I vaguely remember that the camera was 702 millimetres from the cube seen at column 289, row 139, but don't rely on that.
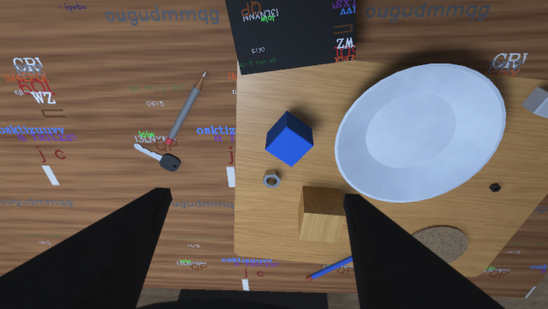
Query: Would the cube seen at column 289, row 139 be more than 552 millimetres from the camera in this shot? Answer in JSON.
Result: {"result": false}
